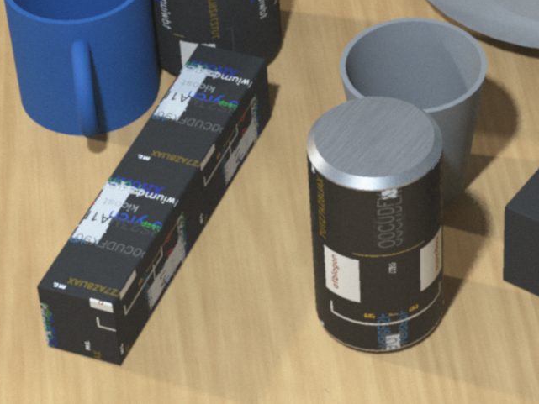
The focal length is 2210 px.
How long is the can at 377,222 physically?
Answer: Roughly 5.2in.
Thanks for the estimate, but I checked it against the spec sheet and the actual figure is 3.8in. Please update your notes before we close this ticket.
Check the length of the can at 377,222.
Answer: 3.8in.
